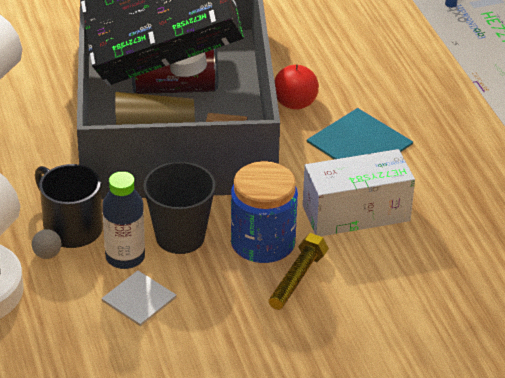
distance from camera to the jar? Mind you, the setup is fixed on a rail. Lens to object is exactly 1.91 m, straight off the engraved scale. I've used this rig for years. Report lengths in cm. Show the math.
Distance ≈ 191.0 cm (your figure)
No estimate is needed, so the answer is 191.0 cm.
